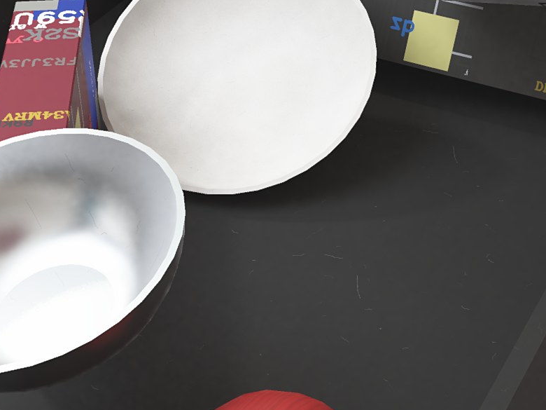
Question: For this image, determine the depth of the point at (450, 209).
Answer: Depth: 65.7 cm.

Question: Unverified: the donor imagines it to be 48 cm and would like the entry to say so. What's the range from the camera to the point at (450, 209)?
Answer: I'd say 65.7 cm.

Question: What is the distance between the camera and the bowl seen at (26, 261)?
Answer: About 52 cm from the camera.

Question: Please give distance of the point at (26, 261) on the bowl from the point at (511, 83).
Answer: Around 31.8 cm, point to point.

